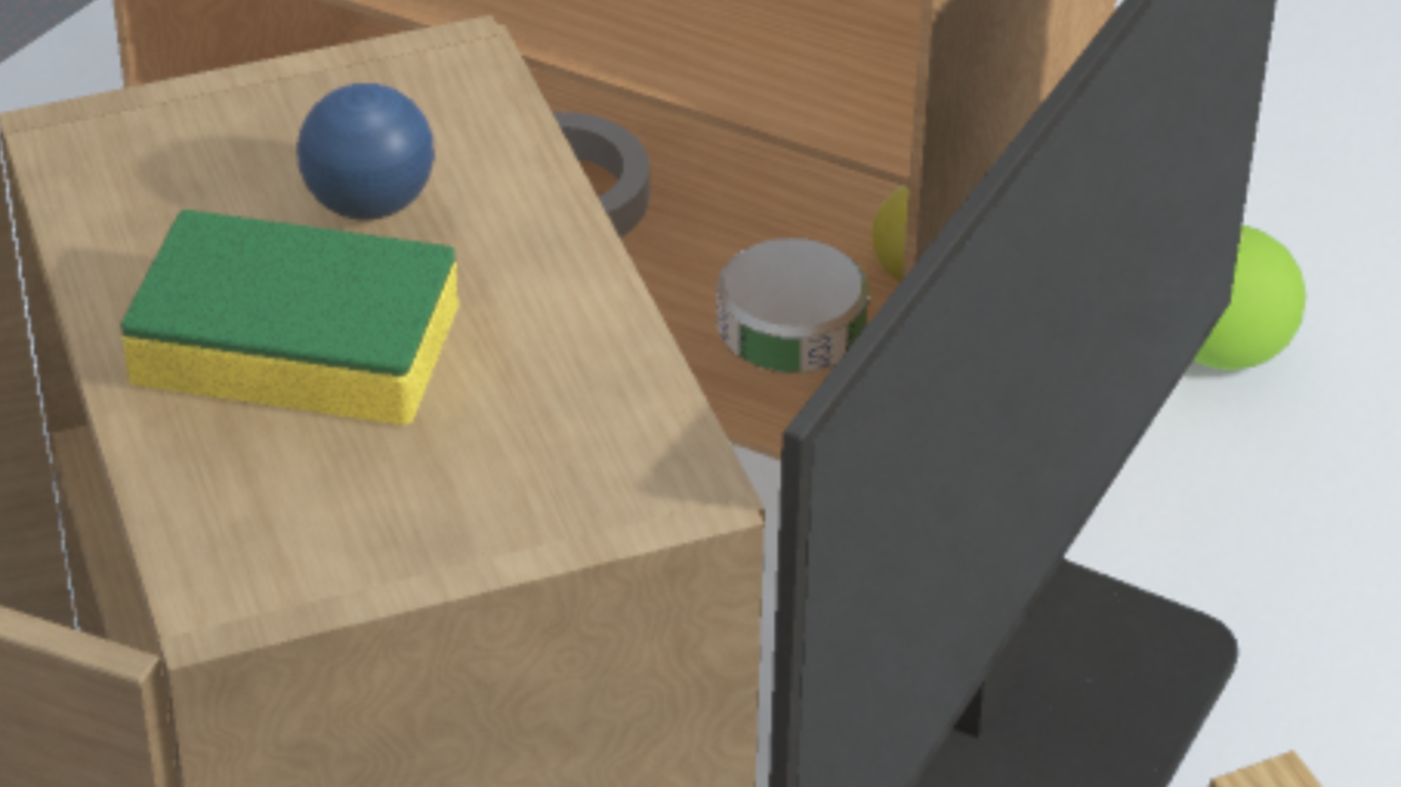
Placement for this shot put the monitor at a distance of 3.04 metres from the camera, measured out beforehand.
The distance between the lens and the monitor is 3.04 metres.
